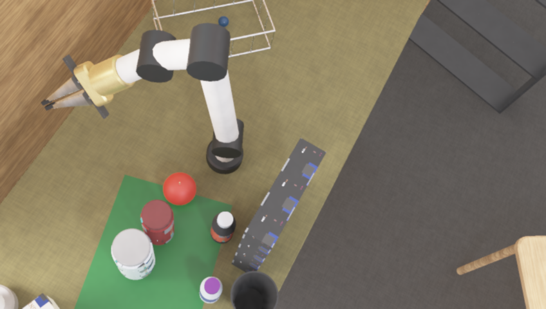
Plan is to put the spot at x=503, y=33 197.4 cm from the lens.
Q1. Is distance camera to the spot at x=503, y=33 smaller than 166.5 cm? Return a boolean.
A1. false

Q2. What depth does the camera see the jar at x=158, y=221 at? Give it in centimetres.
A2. Approximately 108.5 cm.

